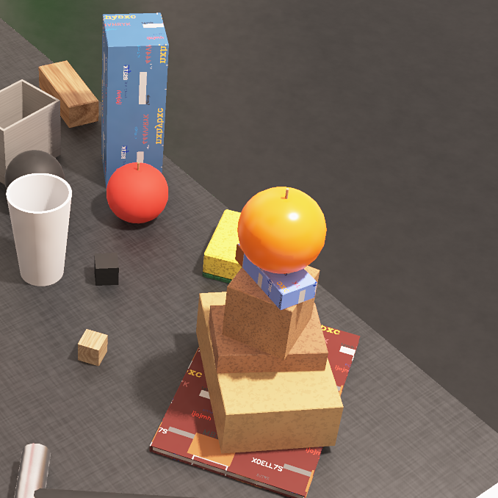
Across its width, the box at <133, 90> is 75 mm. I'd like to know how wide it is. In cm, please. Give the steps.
Actual span = 7.5 cm (from the question)
No estimate is needed, so the answer is 7.5 cm.
